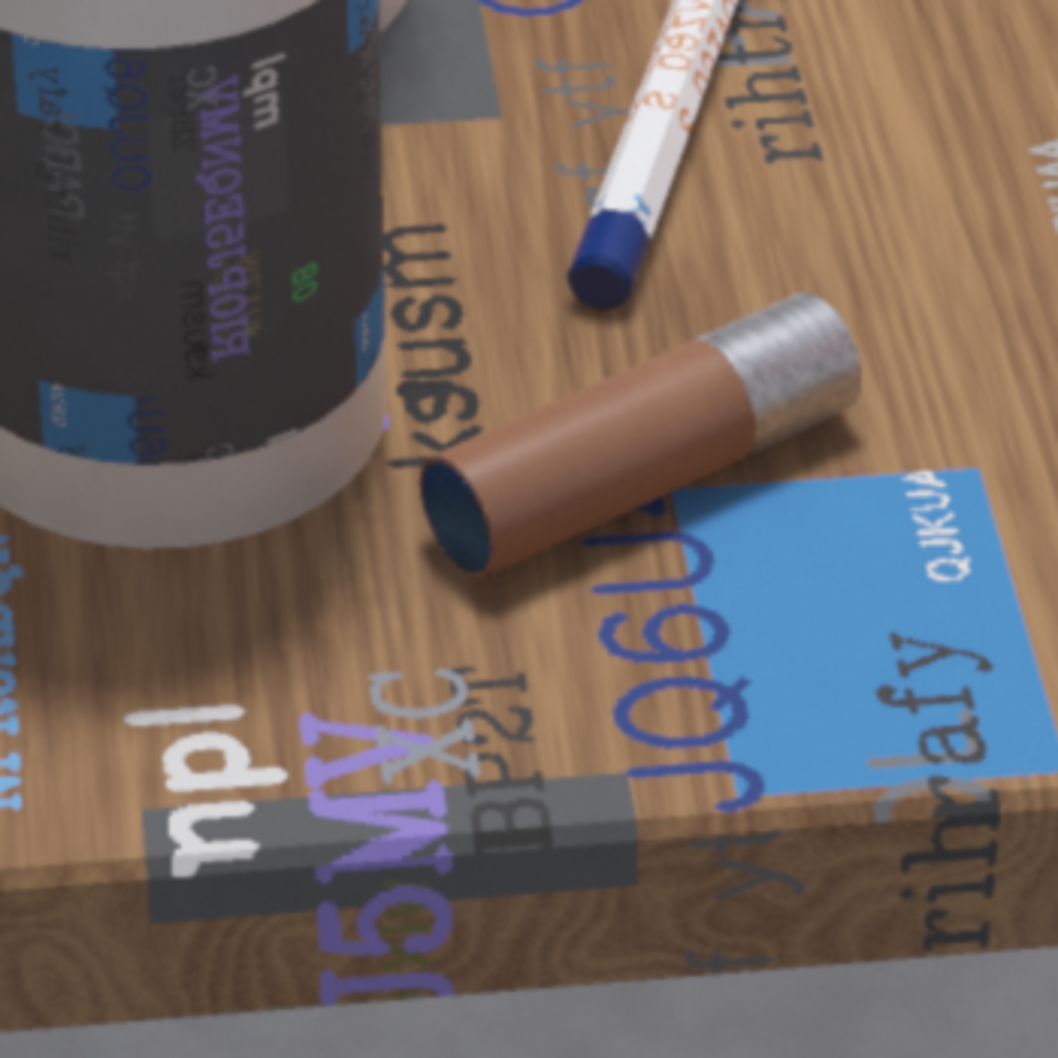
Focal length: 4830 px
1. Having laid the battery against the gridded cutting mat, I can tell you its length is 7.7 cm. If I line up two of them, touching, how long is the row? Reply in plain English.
That comes to 15.4 cm.
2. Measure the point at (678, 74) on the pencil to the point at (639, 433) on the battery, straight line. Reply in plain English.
11.3 cm
